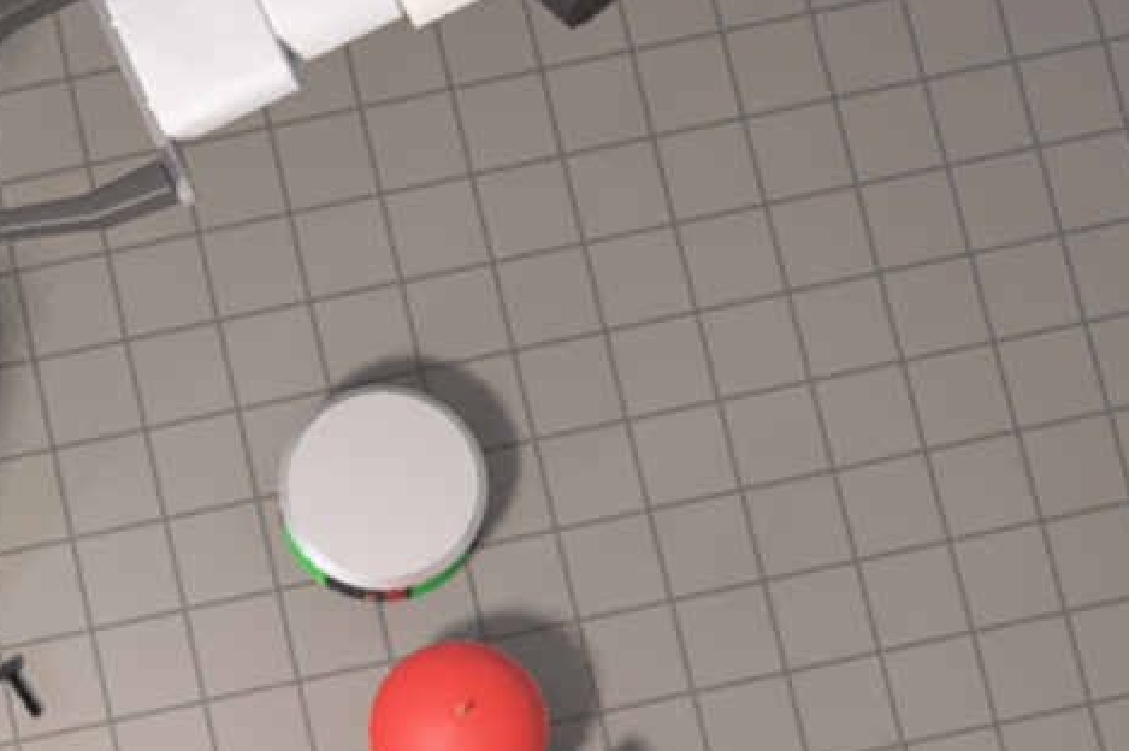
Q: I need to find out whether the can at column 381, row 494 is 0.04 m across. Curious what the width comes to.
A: 0.08 m.
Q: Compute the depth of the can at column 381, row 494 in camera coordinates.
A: 1.92 m.
